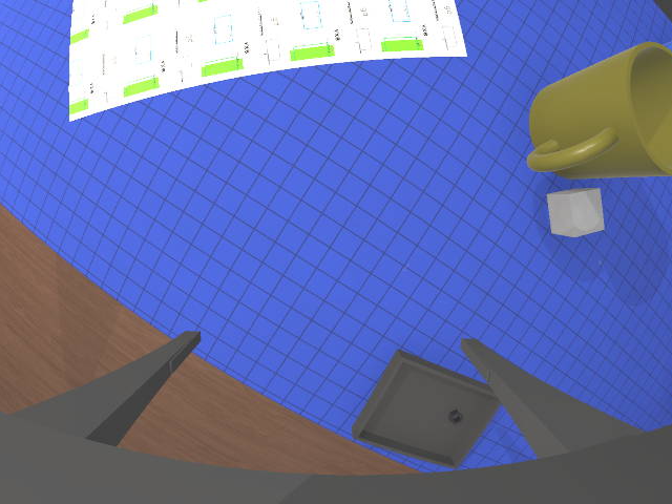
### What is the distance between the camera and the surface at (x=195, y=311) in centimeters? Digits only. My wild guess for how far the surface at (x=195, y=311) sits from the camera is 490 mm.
25.1

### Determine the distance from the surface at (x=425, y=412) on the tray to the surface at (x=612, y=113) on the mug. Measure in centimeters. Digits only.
23.5

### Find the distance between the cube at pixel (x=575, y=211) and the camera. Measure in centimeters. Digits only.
22.1

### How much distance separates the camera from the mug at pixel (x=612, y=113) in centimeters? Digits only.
15.2

